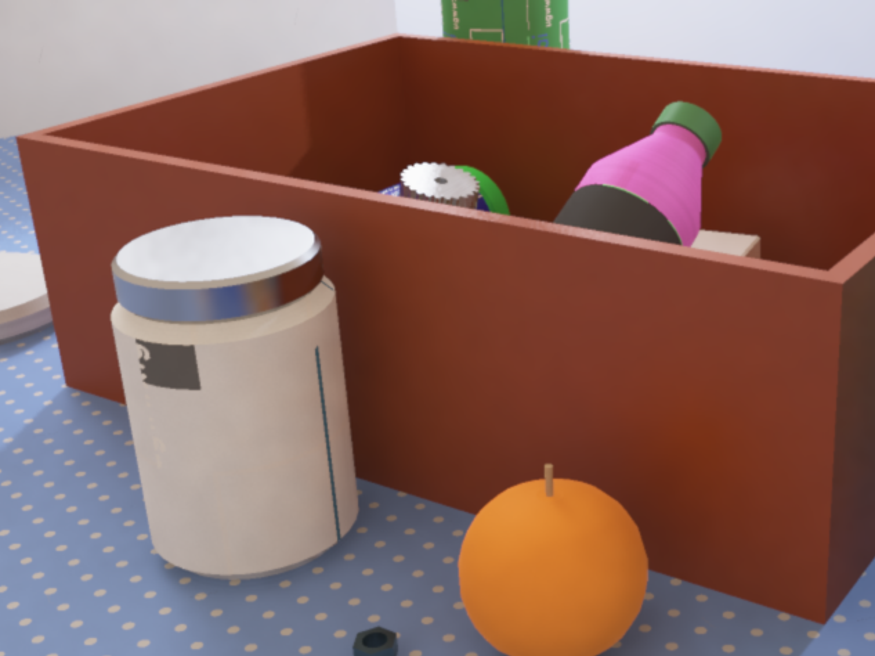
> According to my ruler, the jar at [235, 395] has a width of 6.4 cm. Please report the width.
6.4 cm
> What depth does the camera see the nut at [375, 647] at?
37.7 cm
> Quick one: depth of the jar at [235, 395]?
38.3 cm
